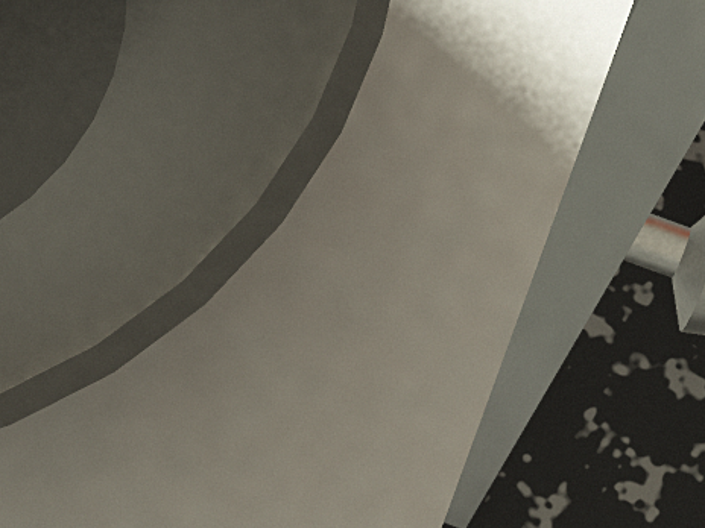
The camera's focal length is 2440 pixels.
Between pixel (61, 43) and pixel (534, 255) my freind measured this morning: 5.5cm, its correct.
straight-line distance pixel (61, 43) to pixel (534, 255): 5.5cm
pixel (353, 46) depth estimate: 22.5cm
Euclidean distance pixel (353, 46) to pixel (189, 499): 5.4cm
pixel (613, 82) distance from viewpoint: 31.4cm
